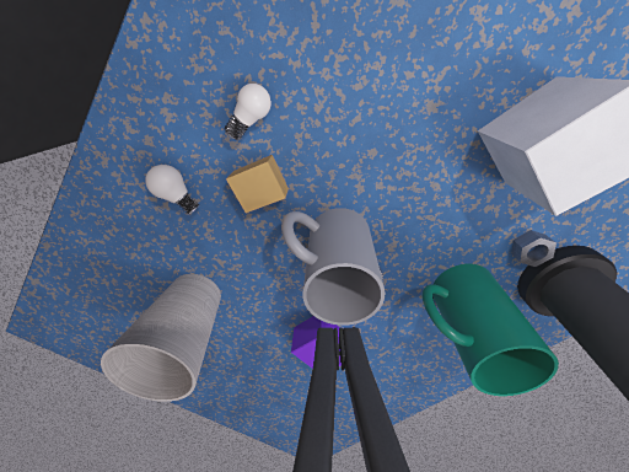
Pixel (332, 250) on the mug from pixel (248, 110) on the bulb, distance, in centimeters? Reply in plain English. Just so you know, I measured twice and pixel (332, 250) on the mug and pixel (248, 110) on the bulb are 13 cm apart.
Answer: It's 13 centimetres.
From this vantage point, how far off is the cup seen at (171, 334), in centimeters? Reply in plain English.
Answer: The camera is 26.4 centimetres from the cup seen at (171, 334).
